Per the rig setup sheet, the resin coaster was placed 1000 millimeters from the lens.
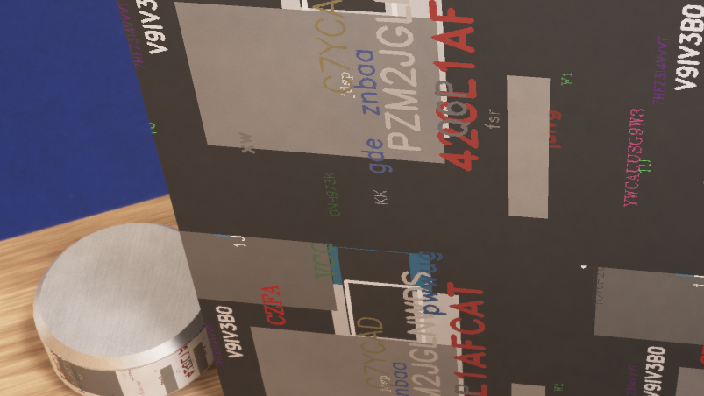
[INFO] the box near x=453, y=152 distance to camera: 511 millimeters.
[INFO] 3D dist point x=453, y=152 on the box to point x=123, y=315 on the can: 219 millimeters.
